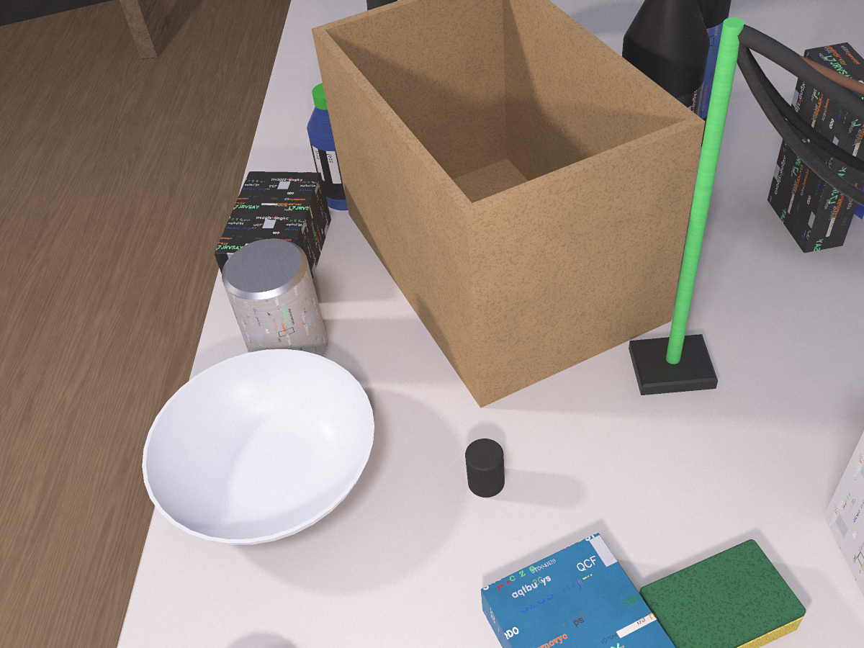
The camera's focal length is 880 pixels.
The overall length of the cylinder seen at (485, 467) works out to 5 cm.
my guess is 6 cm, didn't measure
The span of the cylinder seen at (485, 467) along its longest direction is 5 cm.
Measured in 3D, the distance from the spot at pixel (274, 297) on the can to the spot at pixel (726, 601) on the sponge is 41 cm.
